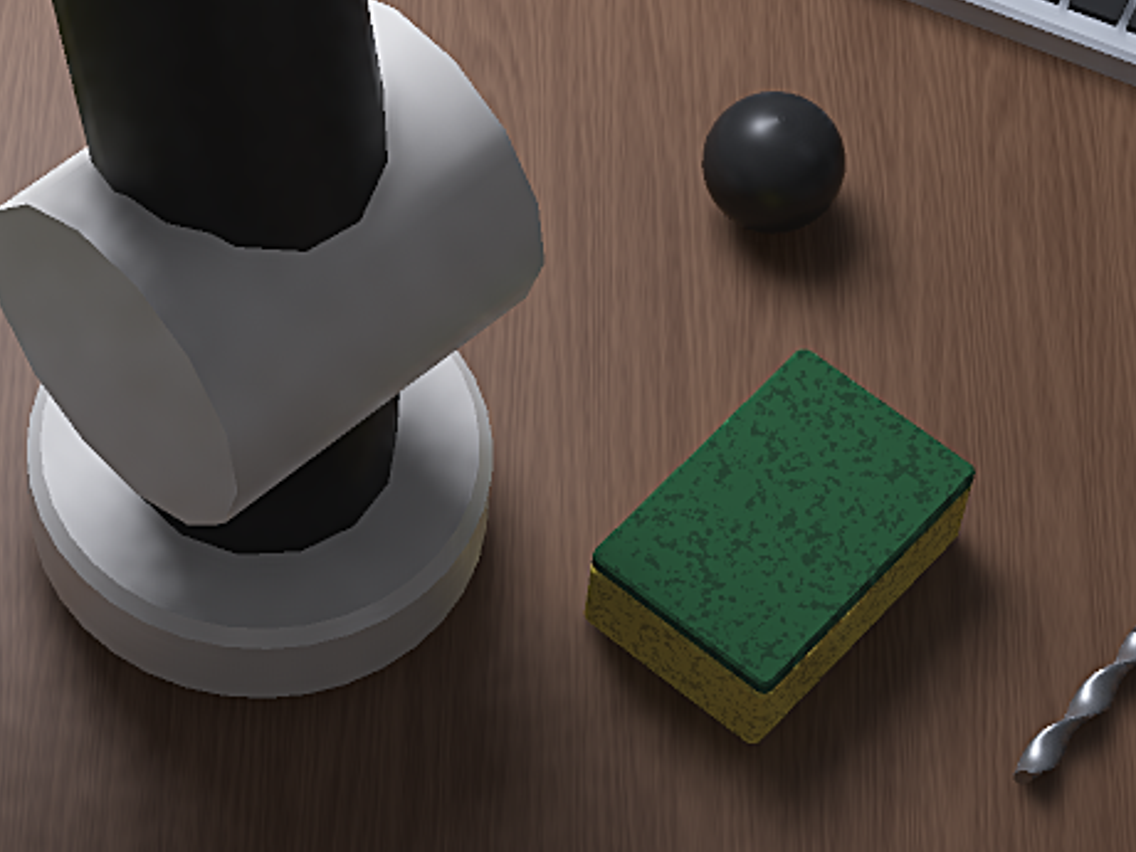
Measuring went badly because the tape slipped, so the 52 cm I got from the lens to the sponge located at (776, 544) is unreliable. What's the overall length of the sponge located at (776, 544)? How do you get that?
Depth ≈ 117.5 cm
Opposite edges: (654, 670), (899, 415)
Size in pixels = √((899 - 654)² + (670 - 415)²) = 354 px
Focal length ≈ 4190 px
True size = depth × size in pixels / focal length = 117.5 × 354 / 4190 = 9.9 cm
